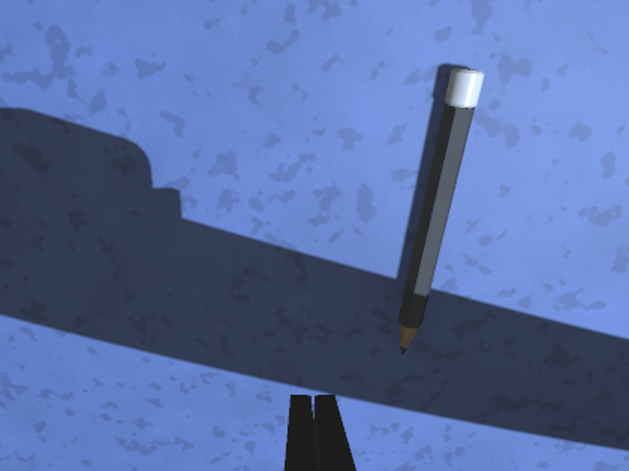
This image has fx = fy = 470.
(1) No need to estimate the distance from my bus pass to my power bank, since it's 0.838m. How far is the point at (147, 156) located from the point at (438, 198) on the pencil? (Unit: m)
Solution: The segment joining the point at (438, 198) on the pencil and the point at (147, 156) has a length of 0.112m.
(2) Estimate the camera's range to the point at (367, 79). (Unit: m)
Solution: Seen from the camera, the point at (367, 79) lies at a depth of 0.175m.
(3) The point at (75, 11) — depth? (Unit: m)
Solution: Along the camera's viewing axis, the point at (75, 11) is 0.161m out.
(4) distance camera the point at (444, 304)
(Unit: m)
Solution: Measured from the camera, the point at (444, 304) is 0.213m away.
